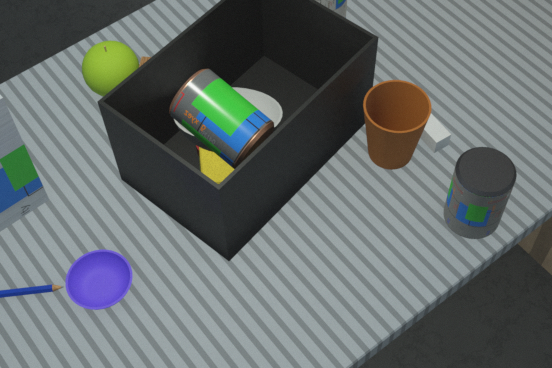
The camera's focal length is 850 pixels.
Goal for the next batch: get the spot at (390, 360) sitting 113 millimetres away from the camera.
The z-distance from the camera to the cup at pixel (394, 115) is 1170 millimetres.
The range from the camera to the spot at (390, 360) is 1759 millimetres.
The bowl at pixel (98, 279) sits 1081 millimetres from the camera.
